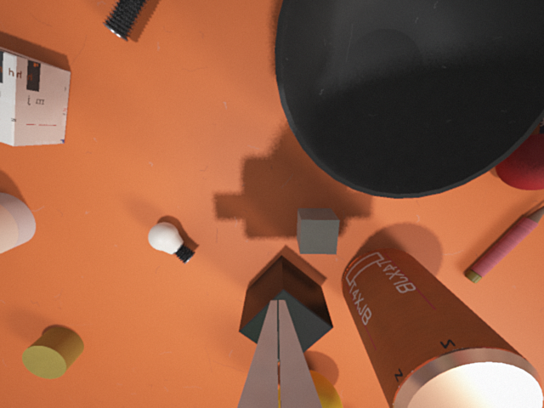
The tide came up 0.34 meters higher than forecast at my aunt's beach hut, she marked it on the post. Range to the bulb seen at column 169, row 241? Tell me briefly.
0.194 meters.
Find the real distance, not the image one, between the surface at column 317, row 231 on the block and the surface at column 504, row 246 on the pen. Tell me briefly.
Close to 0.166 meters.
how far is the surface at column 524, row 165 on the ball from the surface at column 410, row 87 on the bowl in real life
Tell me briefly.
~0.092 meters
